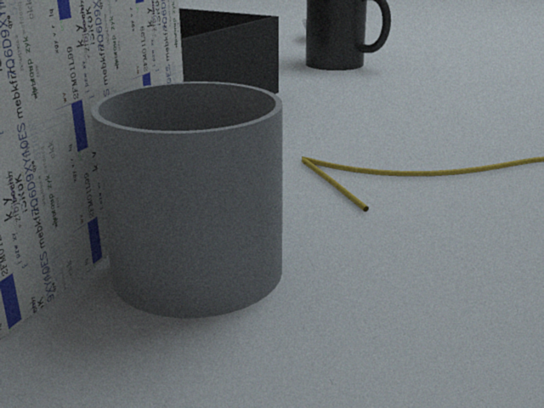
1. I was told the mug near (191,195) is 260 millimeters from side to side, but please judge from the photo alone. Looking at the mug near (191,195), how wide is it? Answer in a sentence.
My estimate is 81 millimeters.
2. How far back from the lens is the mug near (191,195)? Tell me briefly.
265 millimeters from the camera.
